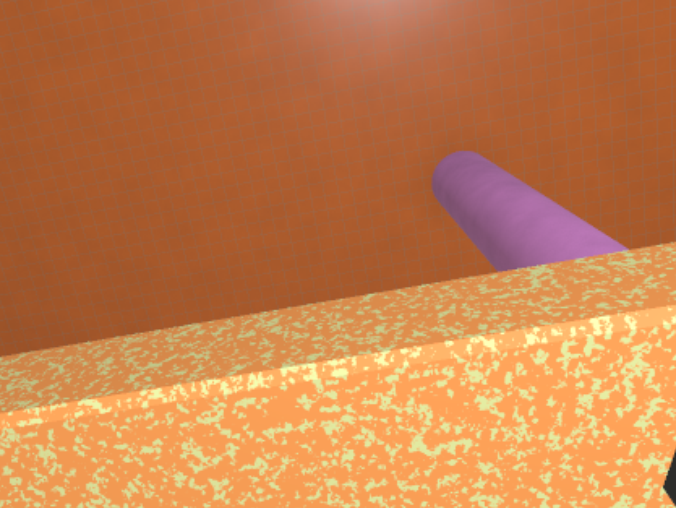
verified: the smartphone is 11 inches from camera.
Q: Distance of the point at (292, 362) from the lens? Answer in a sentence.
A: I'd estimate 4.3 inches.
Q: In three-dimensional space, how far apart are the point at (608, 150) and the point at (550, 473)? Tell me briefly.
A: About 38.5 inches apart.
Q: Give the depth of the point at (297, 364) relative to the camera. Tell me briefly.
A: 4.3 inches, roughly.
